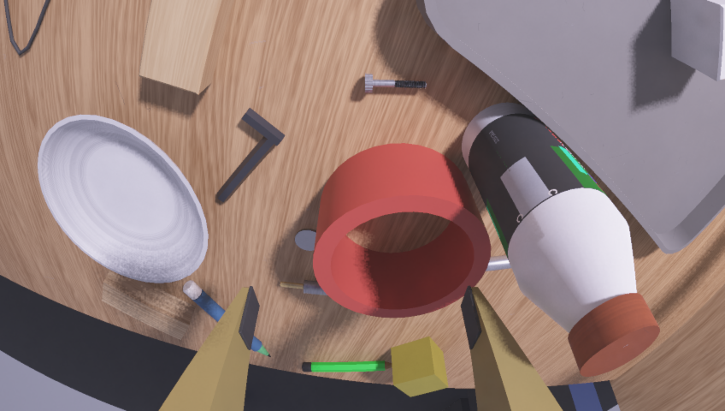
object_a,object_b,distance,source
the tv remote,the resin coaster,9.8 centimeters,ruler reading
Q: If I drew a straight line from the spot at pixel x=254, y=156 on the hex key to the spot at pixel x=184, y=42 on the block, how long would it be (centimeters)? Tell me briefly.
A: Roughly 7.3 cm in a straight line.
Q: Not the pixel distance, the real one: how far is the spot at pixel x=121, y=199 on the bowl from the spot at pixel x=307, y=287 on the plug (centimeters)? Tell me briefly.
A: Around 15 cm.
